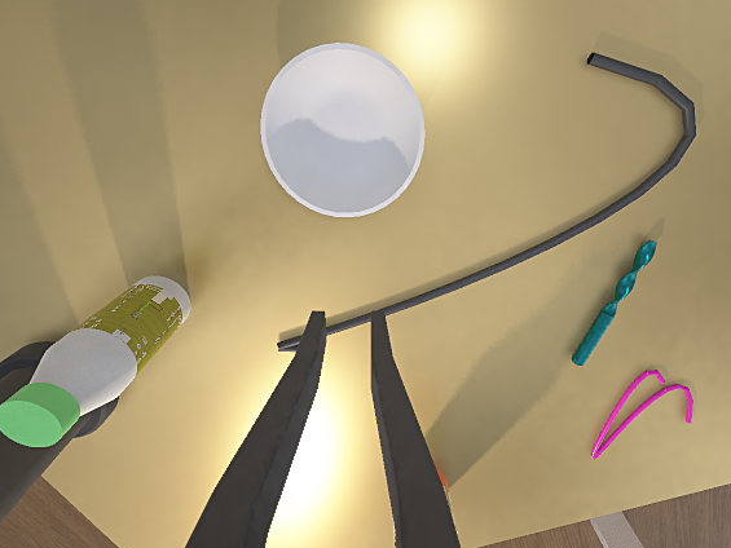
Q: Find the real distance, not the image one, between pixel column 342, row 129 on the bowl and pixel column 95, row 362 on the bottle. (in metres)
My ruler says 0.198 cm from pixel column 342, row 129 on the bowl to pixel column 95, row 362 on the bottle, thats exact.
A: 0.198 cm can't be right. It looks like about 0.198 meters.
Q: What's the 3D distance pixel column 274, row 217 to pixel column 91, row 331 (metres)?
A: 0.13 meters
